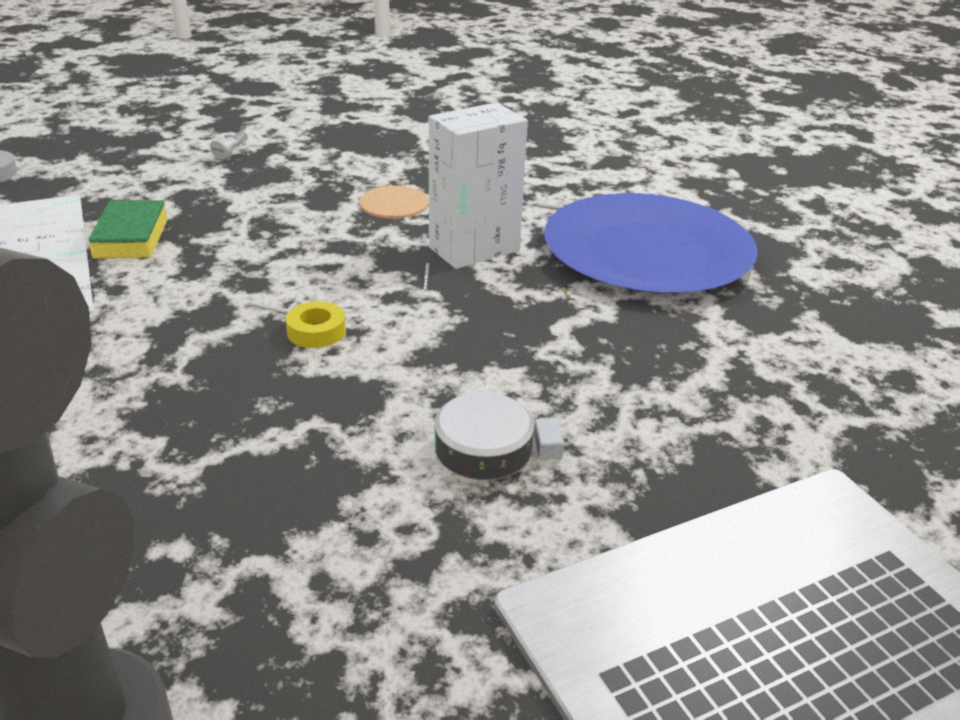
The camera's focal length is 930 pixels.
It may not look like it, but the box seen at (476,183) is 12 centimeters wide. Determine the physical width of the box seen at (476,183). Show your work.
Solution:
Actual size = 12.0 cm (as stated)
So the width is 12.0 cm.
